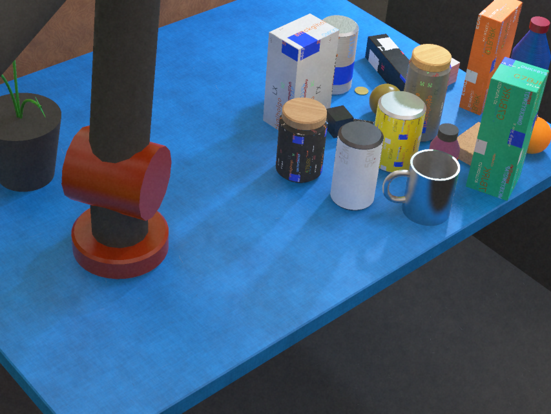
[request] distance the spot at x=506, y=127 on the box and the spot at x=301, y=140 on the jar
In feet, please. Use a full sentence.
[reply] As the crow flies, the spot at x=506, y=127 on the box to the spot at x=301, y=140 on the jar is 1 foot.
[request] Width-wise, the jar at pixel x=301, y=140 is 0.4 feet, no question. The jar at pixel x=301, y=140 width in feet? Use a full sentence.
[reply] Measured across, the jar at pixel x=301, y=140 comes to 0.4 feet.
